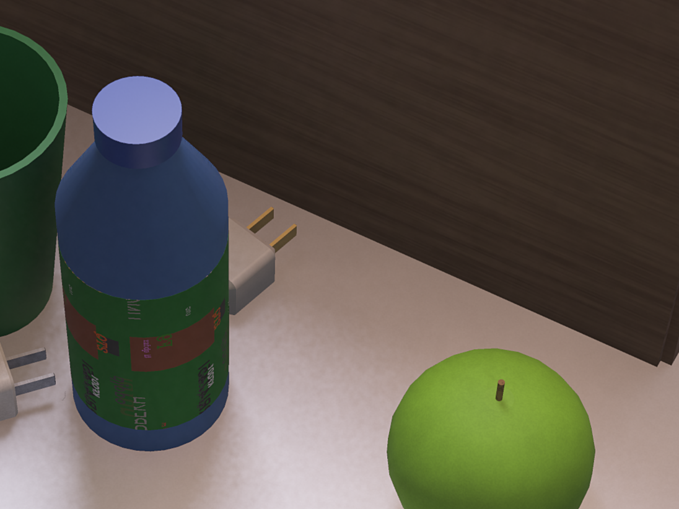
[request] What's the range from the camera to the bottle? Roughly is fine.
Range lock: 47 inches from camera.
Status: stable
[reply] 47 inches, going by the figure you gave.
